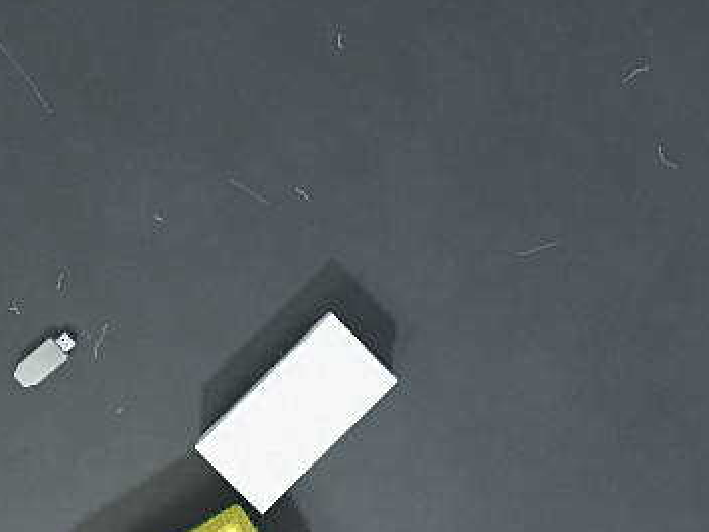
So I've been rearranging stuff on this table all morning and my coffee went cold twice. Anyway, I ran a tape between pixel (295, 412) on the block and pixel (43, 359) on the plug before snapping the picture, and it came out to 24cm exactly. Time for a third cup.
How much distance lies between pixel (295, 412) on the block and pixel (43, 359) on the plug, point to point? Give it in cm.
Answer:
24cm
